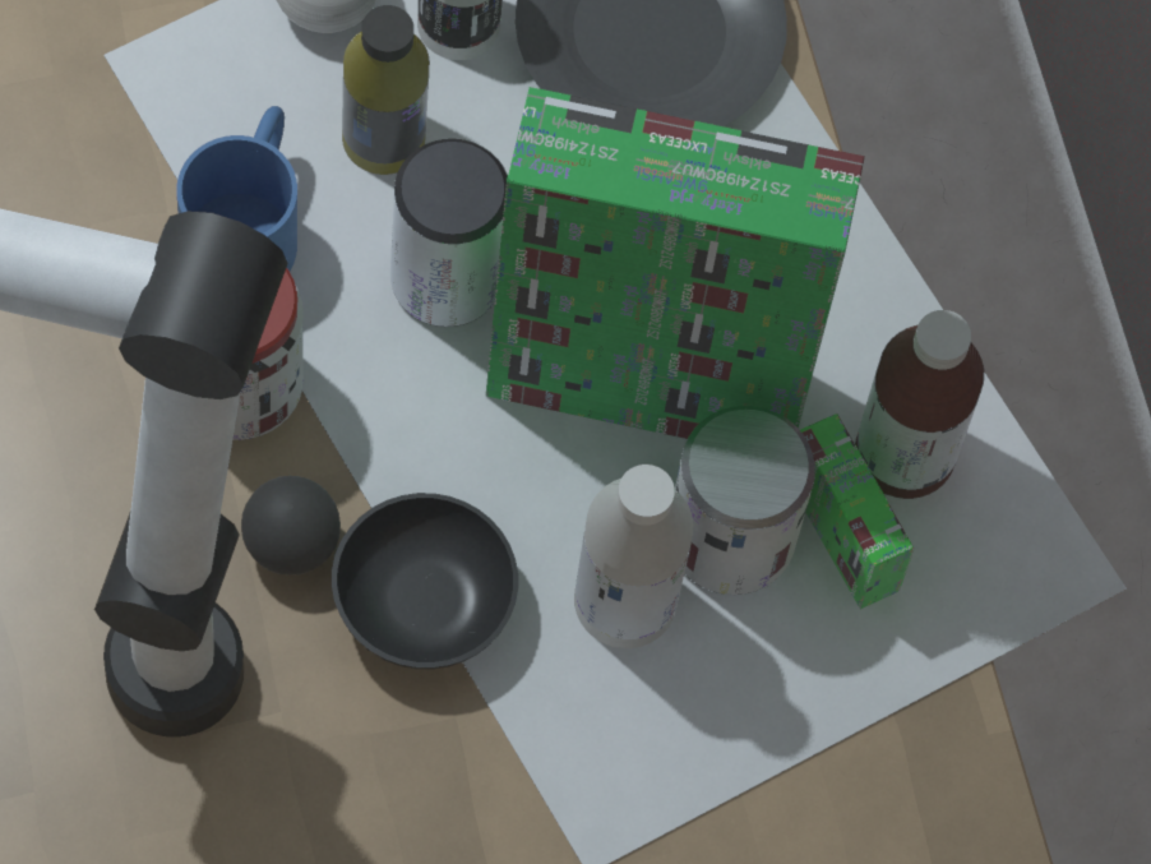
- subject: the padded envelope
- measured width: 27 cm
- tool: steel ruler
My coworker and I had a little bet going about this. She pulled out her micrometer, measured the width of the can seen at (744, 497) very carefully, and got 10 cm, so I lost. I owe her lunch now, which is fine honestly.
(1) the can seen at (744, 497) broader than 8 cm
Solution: yes
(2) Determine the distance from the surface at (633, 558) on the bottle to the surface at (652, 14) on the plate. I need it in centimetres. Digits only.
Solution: 59
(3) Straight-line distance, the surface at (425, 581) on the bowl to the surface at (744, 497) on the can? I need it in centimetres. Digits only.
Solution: 28
